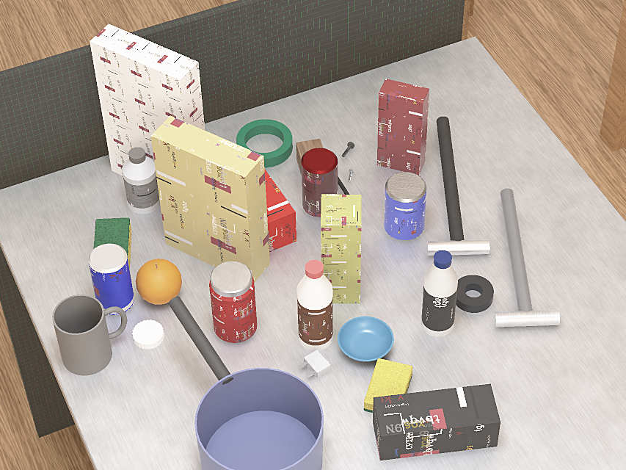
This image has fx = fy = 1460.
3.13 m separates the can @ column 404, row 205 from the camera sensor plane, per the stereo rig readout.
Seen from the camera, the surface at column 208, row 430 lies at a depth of 2.85 m.
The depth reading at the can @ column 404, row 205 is 3.13 m.
